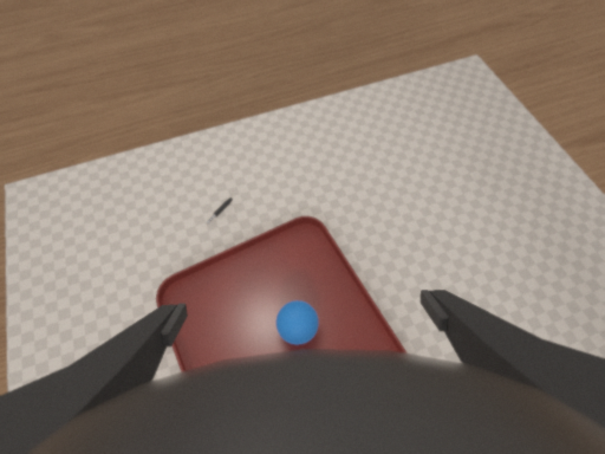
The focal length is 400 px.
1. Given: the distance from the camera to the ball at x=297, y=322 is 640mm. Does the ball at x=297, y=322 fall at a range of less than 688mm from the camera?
Yes
